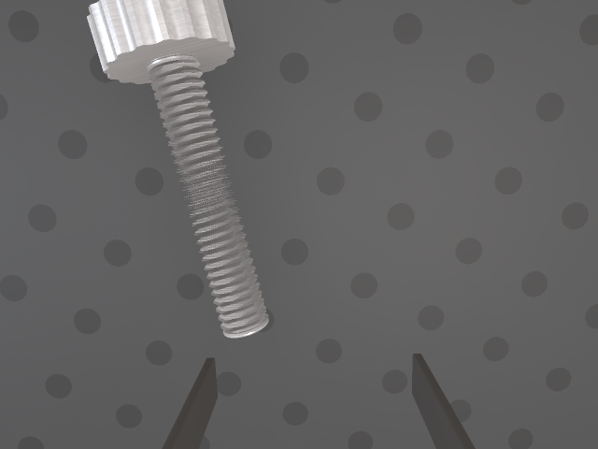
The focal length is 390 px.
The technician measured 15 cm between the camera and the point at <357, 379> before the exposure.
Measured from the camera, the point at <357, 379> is 15 cm away.
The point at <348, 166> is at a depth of 14 cm.
